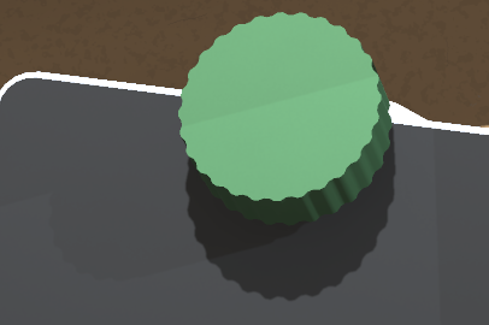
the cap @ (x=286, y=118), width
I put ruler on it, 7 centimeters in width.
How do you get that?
True span: about 7.0 cm, as given
No estimate is needed, so the answer is 7.0 cm.
